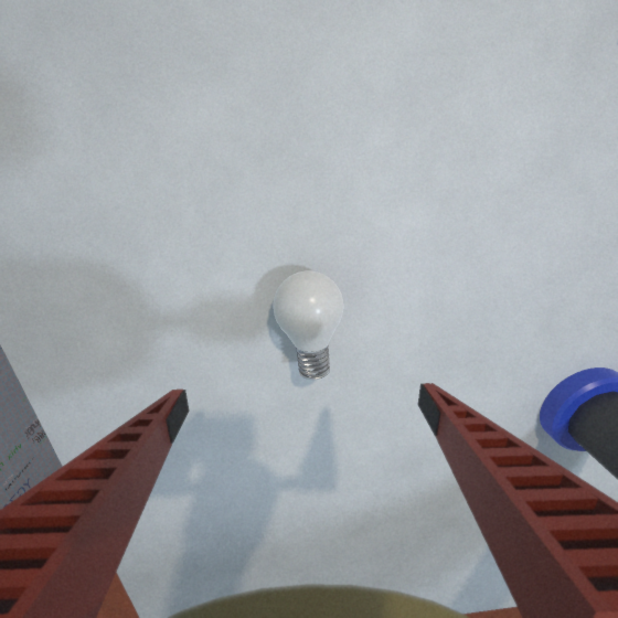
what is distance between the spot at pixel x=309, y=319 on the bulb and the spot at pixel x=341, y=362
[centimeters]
9cm.
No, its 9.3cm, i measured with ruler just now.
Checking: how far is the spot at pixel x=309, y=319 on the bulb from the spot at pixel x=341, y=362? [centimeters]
9.3cm.
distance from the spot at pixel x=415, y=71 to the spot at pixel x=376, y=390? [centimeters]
25.7cm.
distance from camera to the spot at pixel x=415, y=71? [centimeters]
21.3cm.
